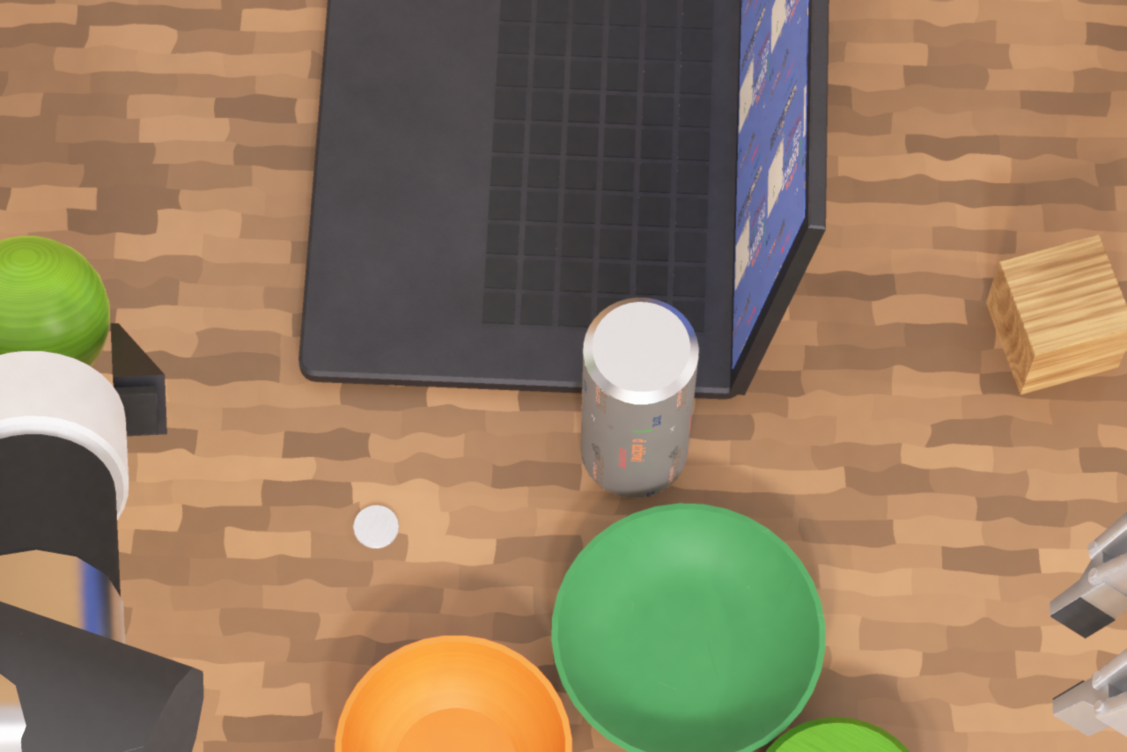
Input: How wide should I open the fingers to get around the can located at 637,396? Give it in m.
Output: 0.05
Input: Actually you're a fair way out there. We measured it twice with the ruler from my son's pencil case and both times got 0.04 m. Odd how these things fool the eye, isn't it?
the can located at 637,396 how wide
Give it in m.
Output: 0.04
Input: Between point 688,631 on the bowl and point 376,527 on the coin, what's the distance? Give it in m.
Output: 0.12
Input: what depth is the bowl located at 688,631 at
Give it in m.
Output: 1.2
